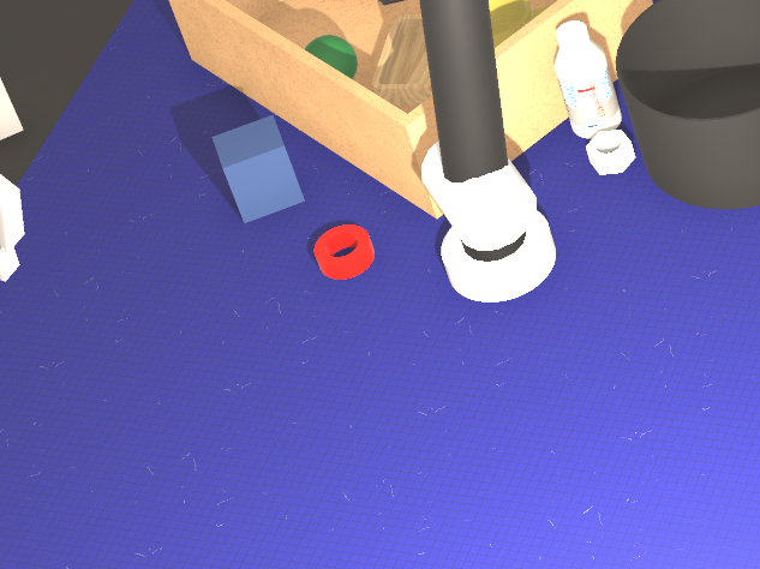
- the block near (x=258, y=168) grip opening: 0.06 meters
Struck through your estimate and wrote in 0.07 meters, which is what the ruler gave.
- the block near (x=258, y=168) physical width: 0.07 meters
